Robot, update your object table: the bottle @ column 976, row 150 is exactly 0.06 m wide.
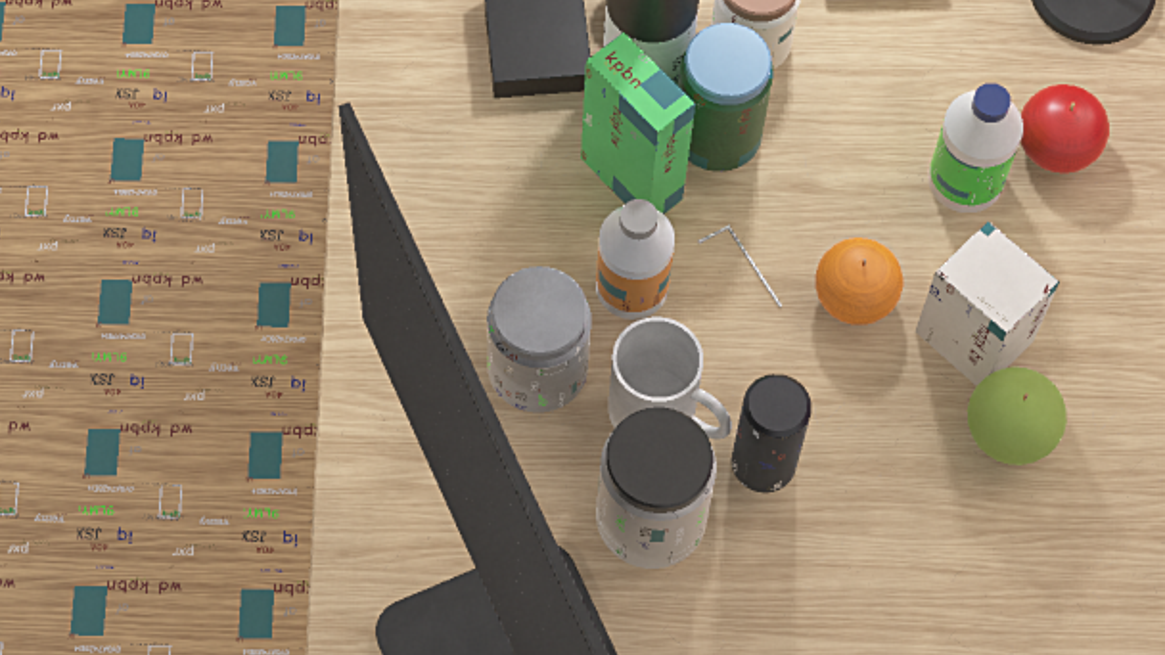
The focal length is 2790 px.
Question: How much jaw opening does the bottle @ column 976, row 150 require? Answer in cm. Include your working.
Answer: True size ≈ 6.0 cm (as stated)
So the width is 6.0 cm.
